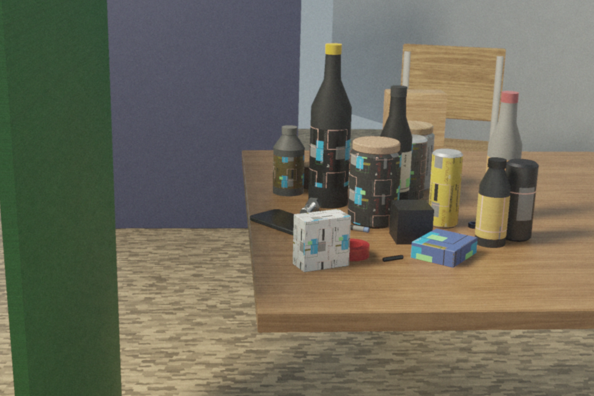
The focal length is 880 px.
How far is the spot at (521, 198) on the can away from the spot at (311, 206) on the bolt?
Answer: 0.37 m
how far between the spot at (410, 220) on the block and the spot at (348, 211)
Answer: 0.15 m
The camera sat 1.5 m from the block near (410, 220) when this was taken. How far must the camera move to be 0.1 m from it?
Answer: 1.4 m
